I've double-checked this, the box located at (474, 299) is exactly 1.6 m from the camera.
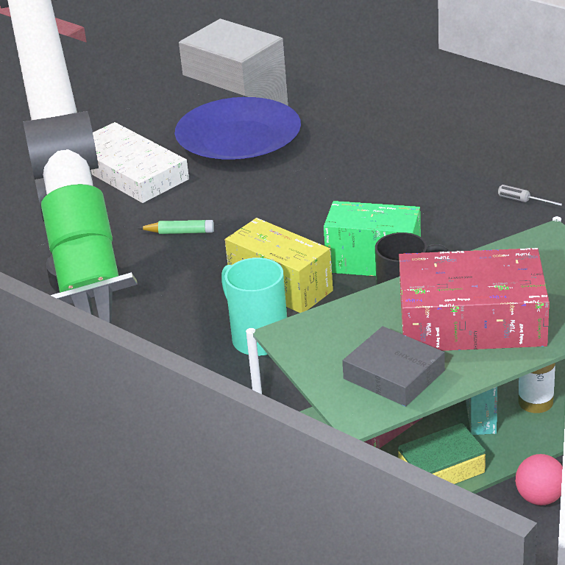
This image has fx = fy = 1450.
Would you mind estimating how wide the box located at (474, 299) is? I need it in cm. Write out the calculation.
Depth ≈ 160.0 cm (given)
Endpoints: (401, 303), (547, 296)
Size in the image = √((547 - 401)² + (303 - 296)²) = 146 px
True size = depth · size in the image / focal length = 160.0 · 146 / 1450 = 16.1 cm
